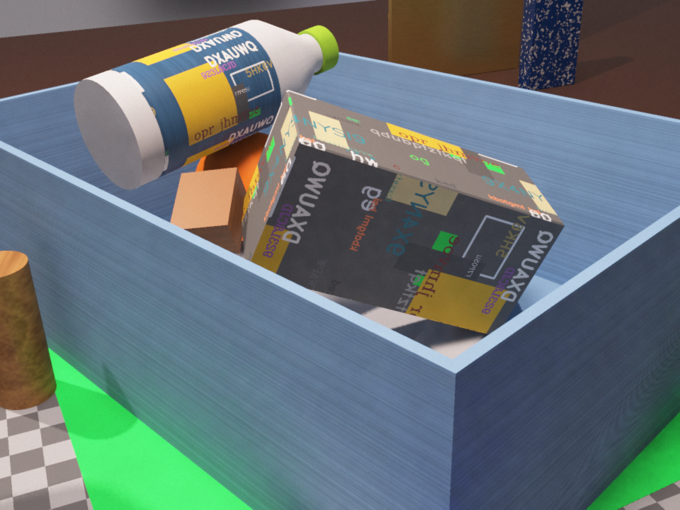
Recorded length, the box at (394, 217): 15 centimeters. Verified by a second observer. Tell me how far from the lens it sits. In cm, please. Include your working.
Real size ≈ 15.0 cm (your figure)
Edge pixels: (253, 174), (537, 269)
Apparent size = √((537 - 253)² + (269 - 174)²) = 299 px
Focal length ≈ 800 px
Distance = focal length · real size / apparent size = 800 · 15.0 / 299 = 40.1 cm
